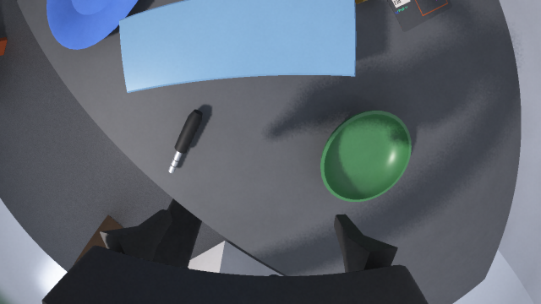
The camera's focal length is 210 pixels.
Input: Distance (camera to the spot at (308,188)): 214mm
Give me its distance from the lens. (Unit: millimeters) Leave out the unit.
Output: 214
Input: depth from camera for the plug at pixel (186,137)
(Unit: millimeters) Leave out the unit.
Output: 172
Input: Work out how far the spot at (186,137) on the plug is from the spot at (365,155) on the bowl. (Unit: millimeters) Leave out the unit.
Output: 169
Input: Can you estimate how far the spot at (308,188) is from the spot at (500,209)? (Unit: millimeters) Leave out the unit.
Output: 534
